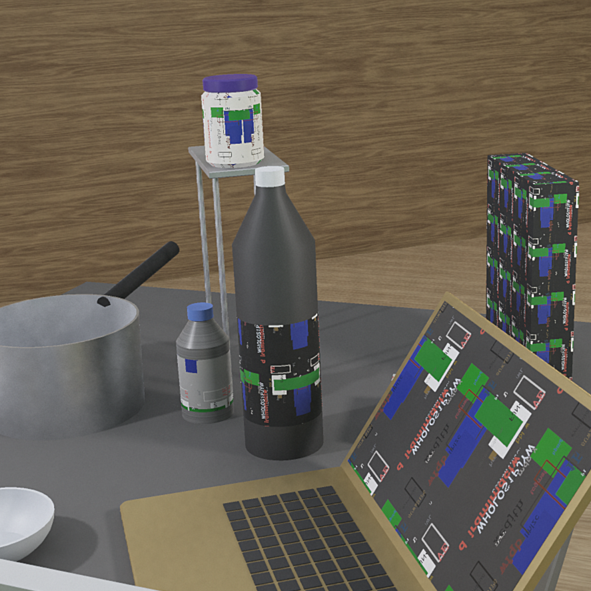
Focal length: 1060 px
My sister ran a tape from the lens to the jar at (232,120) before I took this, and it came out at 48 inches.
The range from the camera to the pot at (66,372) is 47 inches.
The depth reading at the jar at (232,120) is 48 inches.
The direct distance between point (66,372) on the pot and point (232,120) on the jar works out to 14 inches.
